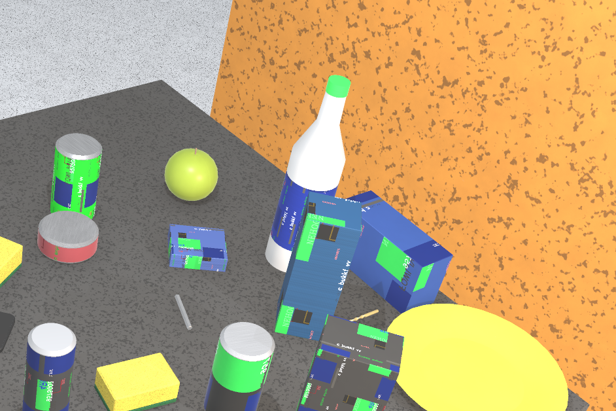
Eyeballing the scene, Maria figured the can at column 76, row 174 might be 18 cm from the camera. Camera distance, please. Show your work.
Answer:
Physical size ~ 6.5 cm
Edges: (53, 172), (98, 177)
Size in pixels = sqrt((98 - 53)**2 + (177 - 172)**2) = 45 px
Focal length ~ 1000 px
Depth = focal length * physical size / size in pixels = 1000 * 6.5 / 45 = 144.4 cm
